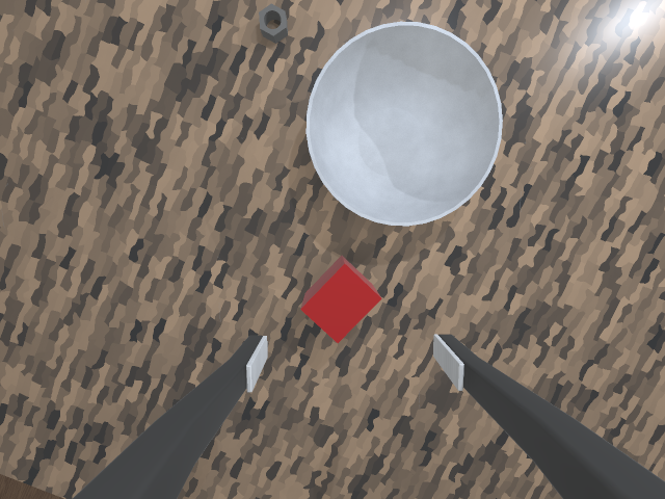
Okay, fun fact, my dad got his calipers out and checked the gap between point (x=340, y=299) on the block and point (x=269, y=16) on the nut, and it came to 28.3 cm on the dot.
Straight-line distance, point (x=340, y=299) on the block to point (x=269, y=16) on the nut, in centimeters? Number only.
28.3
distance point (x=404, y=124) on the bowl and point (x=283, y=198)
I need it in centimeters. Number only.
14.7
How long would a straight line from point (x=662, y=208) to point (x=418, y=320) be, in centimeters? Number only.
29
